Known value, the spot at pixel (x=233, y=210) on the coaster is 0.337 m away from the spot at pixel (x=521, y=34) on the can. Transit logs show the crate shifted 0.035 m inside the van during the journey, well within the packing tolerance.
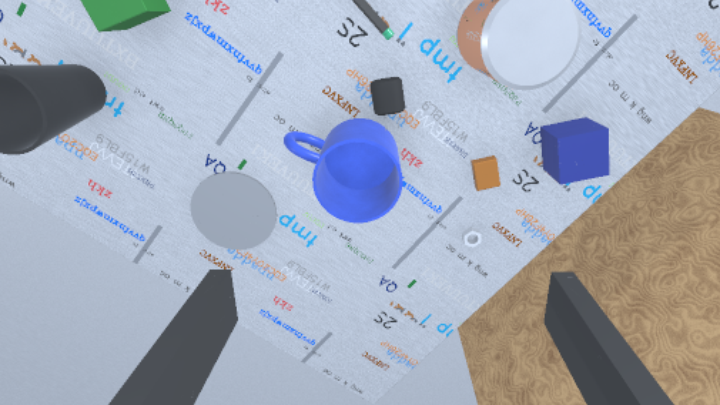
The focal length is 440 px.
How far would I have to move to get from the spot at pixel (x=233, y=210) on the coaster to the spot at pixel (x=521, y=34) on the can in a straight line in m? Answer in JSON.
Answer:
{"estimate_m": 0.337}
